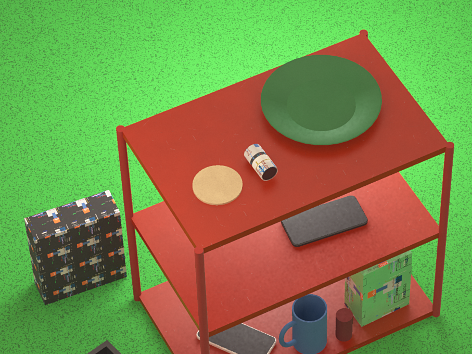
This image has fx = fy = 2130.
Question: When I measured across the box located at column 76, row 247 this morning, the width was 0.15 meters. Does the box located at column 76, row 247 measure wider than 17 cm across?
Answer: no

